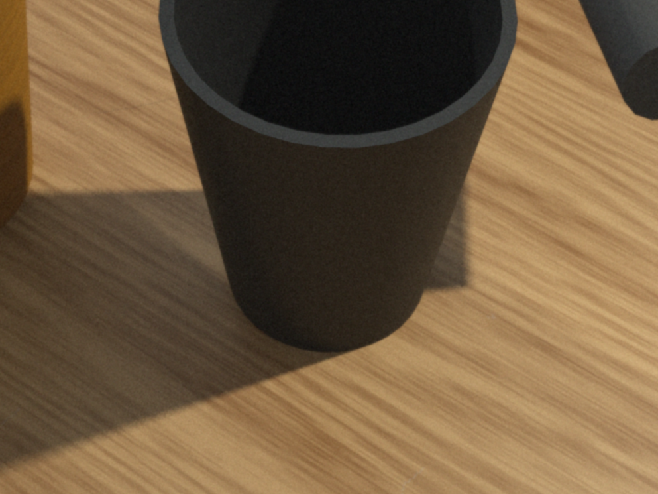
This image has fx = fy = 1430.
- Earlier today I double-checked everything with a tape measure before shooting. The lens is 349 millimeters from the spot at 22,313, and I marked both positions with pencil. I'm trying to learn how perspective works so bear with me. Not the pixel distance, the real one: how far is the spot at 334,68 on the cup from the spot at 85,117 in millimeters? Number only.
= 82
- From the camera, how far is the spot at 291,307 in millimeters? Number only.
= 326
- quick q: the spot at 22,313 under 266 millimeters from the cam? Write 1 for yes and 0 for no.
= 0
